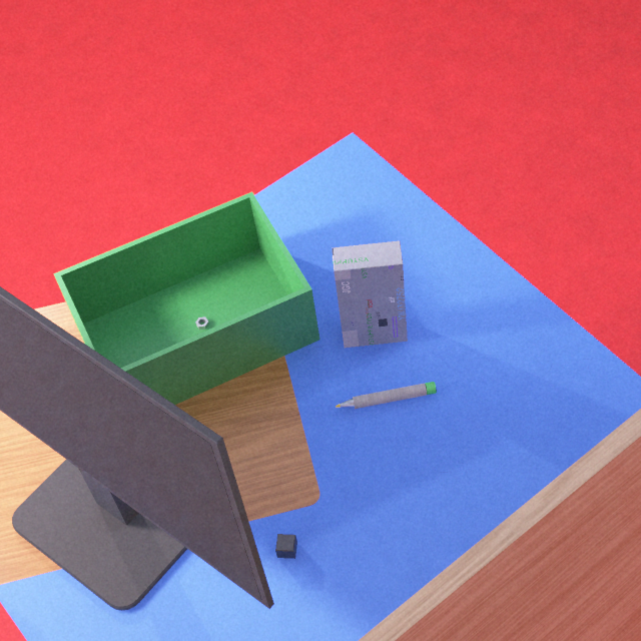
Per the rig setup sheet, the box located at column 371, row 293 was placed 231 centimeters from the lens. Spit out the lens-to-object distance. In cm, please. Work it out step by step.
Distance from the camera = 231.0 cm (your figure)
Answer: 231.0 cm
